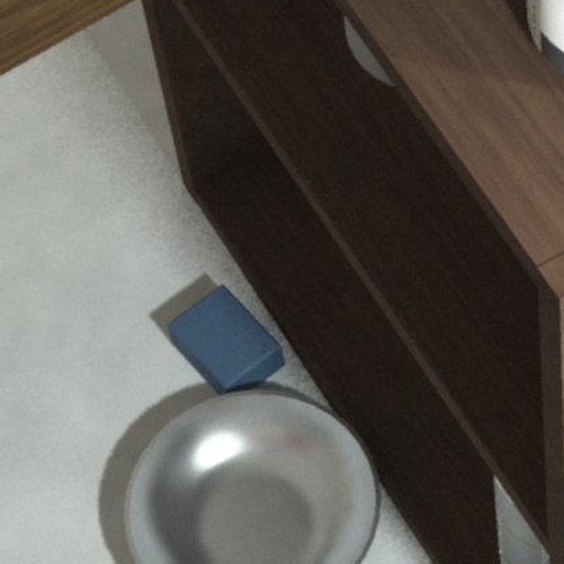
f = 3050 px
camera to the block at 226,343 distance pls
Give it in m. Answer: 1.73 m.
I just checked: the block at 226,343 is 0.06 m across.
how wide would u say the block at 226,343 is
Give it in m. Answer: 0.06 m.
